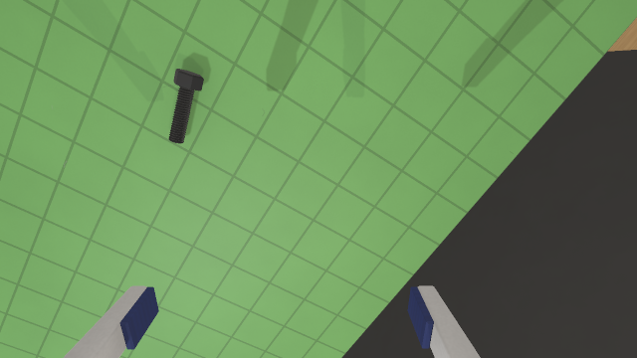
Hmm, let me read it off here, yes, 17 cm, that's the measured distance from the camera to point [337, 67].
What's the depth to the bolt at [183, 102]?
16.4 cm
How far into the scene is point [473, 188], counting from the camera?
20 cm
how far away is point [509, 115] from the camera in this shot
18.4 cm
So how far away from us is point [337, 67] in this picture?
17 cm
